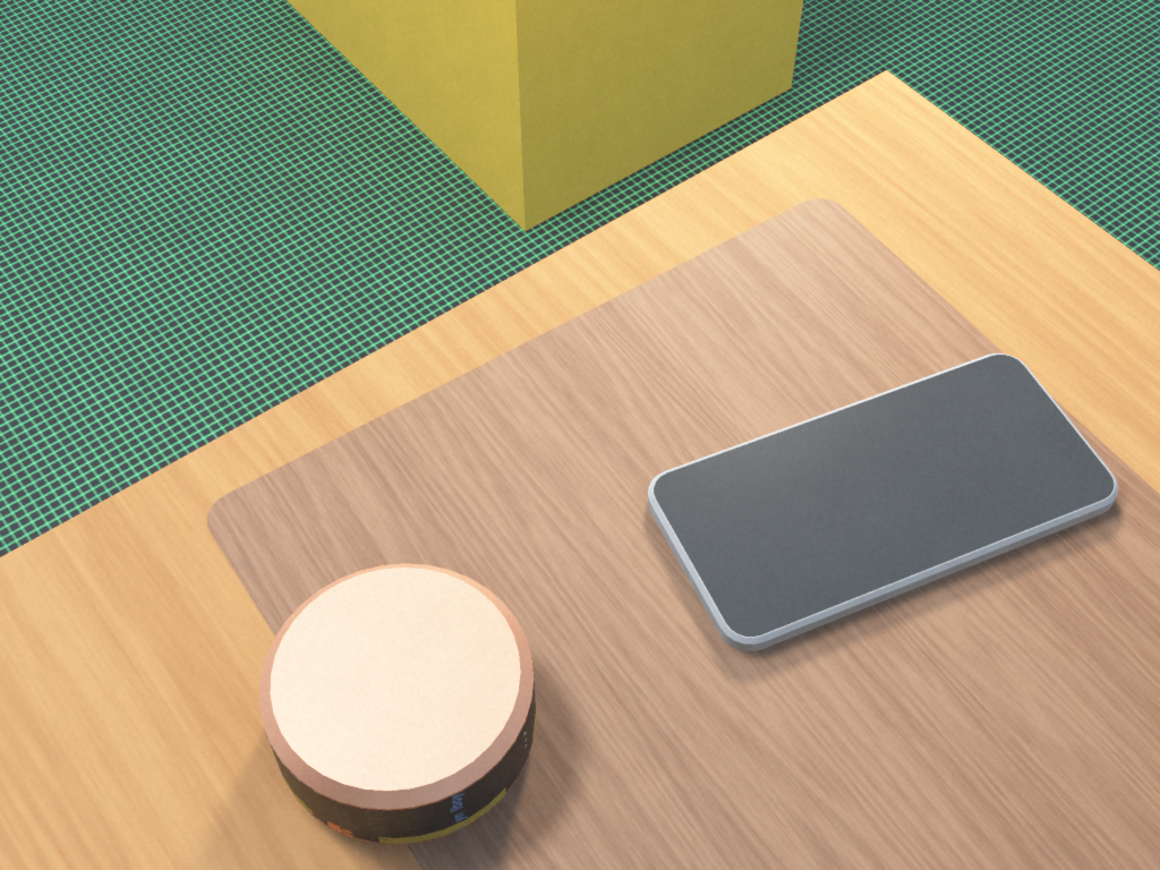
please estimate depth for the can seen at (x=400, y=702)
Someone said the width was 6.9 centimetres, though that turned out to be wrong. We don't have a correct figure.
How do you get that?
True size ≈ 8.3 cm
Edge pixels: (262, 716), (533, 692)
Size in the image = sqrt((533 - 262)^2 + (716 - 692)^2) = 272 px
Focal length ≈ 1510 px
Distance = focal length * true size / size in the image = 1510 * 8.3 / 272 = 46.1 cm
